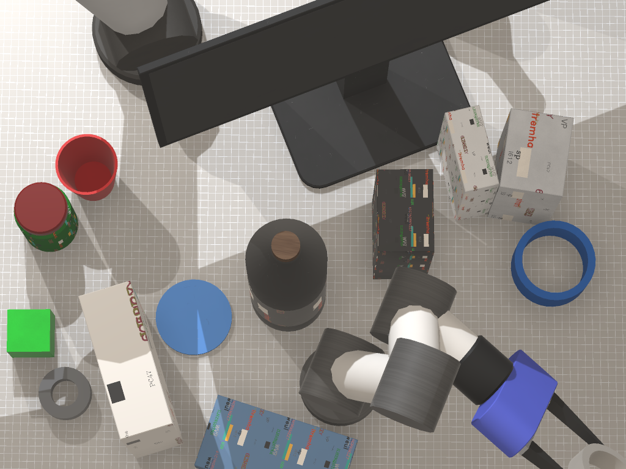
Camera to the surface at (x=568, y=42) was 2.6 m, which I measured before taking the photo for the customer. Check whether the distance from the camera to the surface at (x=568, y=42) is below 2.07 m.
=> no
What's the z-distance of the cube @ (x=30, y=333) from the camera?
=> about 2.48 m
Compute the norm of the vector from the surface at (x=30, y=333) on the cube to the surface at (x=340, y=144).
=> about 0.42 m
